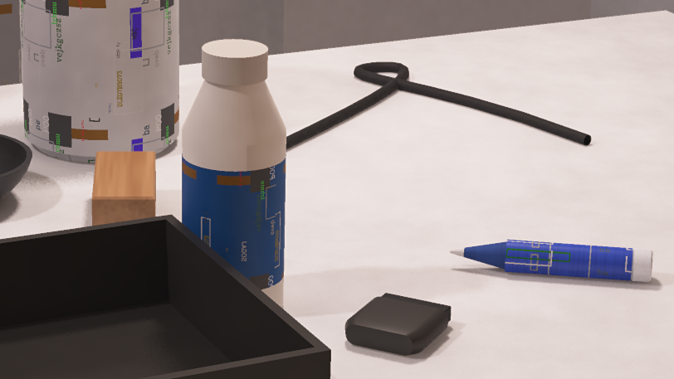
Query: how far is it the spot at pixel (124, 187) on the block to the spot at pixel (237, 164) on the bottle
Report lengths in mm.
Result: 136
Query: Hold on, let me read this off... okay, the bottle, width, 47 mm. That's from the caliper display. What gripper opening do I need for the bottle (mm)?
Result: 47
